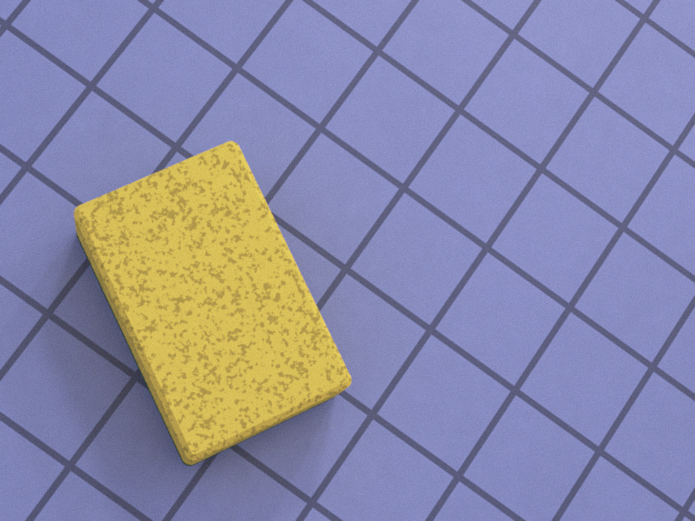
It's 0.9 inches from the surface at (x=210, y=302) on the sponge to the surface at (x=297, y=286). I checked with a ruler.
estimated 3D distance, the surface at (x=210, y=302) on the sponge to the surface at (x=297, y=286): 0.9 inches
